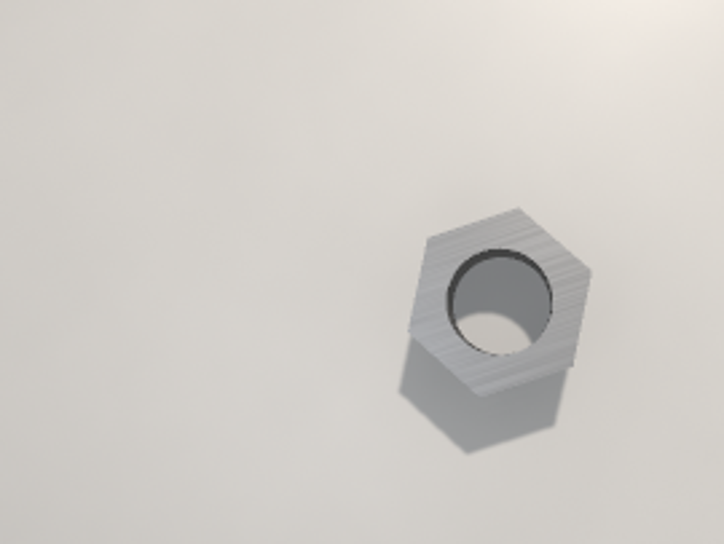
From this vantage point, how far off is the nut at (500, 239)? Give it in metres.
0.208 meters
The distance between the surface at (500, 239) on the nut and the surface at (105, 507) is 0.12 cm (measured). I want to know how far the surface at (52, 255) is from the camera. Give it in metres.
0.25 meters
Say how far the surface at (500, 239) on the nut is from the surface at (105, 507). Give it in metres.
About 0.123 meters, going by the photo. Is 0.12 cm a typo?
